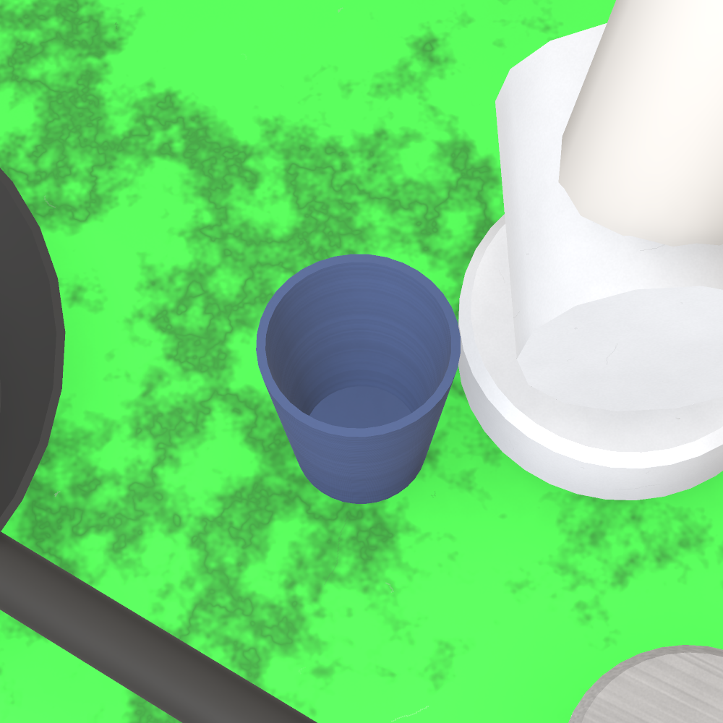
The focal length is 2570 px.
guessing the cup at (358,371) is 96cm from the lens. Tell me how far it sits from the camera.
About 89cm.
